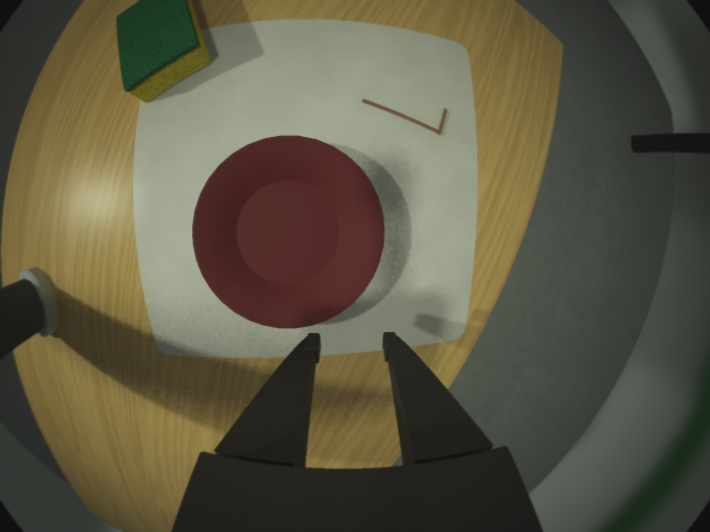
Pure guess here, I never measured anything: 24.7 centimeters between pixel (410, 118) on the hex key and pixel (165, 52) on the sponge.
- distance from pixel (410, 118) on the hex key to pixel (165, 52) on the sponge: 21.7 centimeters
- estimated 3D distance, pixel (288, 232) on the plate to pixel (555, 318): 196.8 centimeters
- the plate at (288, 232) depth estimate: 20.5 centimeters
